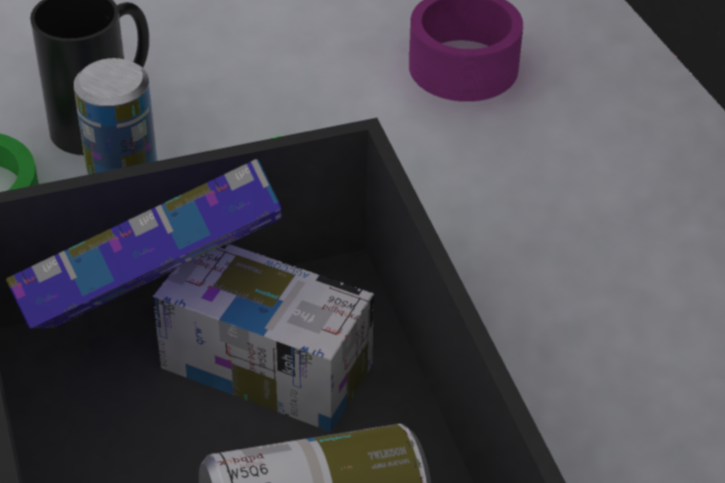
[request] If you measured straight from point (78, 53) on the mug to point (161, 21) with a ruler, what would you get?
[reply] 8.3 inches.
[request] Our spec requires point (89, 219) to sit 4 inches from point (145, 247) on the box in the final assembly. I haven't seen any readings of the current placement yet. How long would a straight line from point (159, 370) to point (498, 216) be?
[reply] 11.6 inches.
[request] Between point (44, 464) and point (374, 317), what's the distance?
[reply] 10 inches.
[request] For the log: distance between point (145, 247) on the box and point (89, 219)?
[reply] 4.1 inches.
